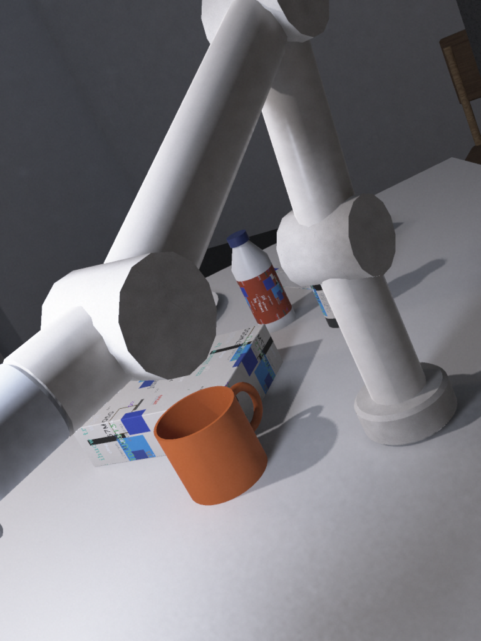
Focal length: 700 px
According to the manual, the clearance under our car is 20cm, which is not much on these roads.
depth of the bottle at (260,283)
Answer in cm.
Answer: about 98.8cm
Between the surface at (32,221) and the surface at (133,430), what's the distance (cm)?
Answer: about 359.8cm
